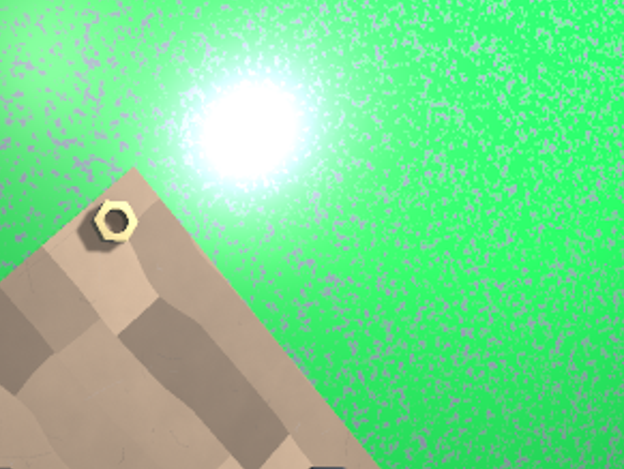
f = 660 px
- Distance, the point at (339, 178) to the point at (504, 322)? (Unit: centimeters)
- 19.4 cm
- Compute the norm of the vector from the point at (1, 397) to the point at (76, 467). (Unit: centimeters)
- 7 cm
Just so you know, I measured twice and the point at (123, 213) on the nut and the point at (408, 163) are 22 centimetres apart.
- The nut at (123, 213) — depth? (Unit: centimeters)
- 39.7 cm
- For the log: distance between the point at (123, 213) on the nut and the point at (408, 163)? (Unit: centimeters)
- 22 cm
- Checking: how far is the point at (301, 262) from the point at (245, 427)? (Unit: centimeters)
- 12 cm
